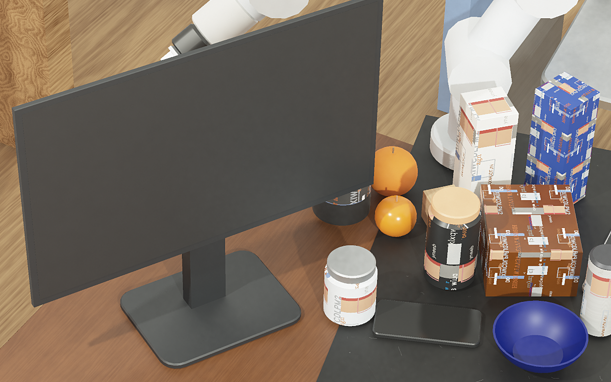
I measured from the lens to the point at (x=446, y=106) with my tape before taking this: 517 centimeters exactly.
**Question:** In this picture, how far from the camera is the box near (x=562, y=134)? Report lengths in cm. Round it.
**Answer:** 312

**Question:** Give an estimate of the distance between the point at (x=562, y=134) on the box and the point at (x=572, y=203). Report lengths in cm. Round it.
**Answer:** 12

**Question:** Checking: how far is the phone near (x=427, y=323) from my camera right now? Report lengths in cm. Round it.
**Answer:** 299

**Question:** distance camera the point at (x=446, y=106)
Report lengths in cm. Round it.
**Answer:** 517

